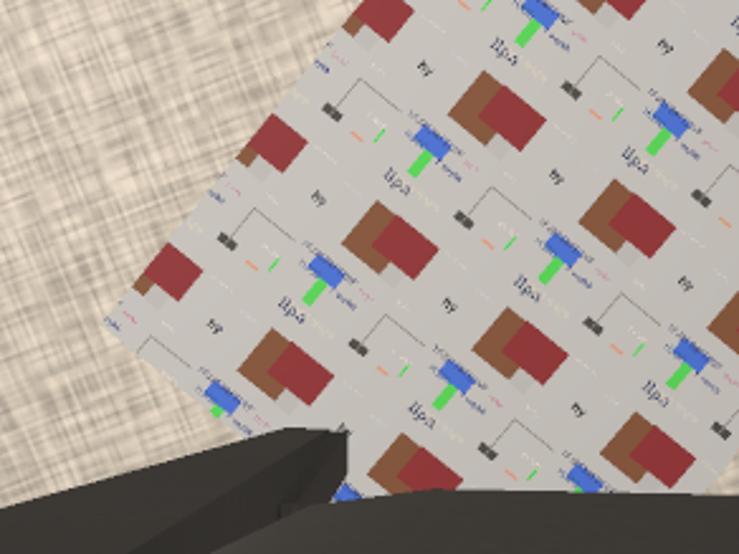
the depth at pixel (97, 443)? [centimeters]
Around 46.1 cm.
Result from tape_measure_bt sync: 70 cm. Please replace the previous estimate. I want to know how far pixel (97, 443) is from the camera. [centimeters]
70 cm.
